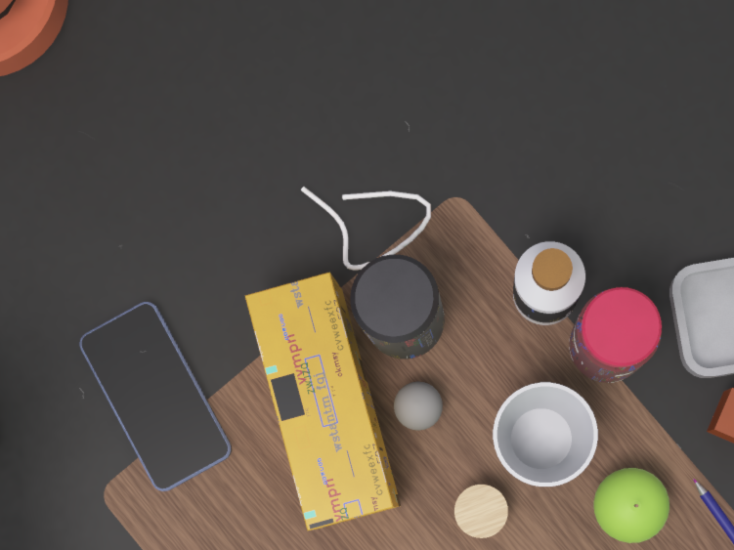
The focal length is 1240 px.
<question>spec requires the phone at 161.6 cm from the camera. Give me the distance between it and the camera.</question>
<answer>102.7 cm</answer>
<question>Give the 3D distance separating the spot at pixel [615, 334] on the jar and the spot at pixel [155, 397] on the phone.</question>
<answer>38.7 cm</answer>
